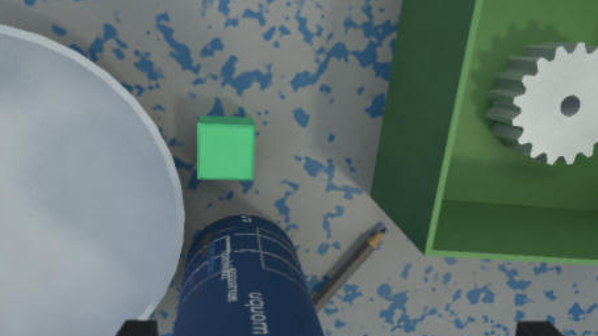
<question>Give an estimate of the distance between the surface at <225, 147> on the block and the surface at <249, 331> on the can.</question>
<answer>3.3 inches</answer>
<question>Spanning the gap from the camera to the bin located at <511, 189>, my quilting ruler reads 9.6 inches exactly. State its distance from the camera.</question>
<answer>9.6 inches</answer>
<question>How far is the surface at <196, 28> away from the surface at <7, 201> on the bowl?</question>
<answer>4.4 inches</answer>
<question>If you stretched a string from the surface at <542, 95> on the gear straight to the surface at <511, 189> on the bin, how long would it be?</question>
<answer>2.1 inches</answer>
